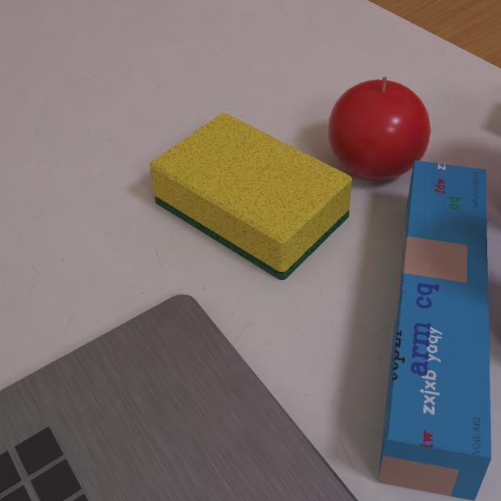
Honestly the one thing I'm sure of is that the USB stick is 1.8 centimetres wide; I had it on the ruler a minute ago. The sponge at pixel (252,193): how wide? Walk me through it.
Depth ≈ 43.3 cm
Opposite edges: (217, 240), (279, 140)
Apparent size = √((279 - 217)² + (240 - 140)²) = 118 px
Focal length ≈ 700 px
True size = depth · apparent size / focal length = 43.3 · 118 / 700 = 7.3 cm
